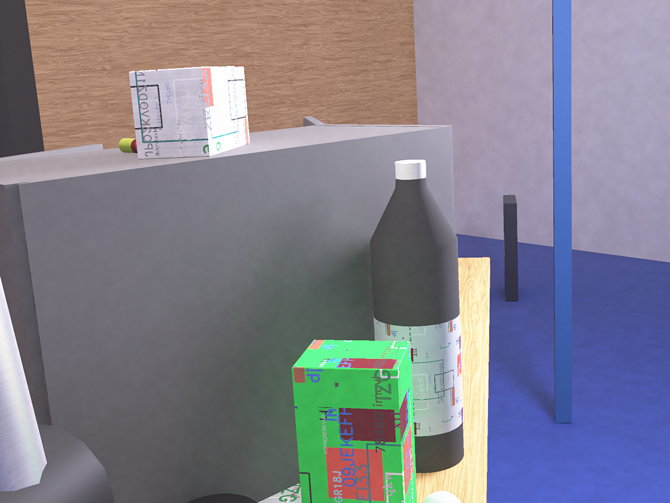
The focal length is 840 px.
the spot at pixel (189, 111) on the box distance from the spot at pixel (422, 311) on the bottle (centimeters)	29
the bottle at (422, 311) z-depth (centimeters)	81.9
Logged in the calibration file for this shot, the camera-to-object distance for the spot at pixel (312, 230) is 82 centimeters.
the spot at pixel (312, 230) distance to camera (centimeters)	82
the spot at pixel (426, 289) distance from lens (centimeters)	81.3
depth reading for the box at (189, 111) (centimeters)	74.4
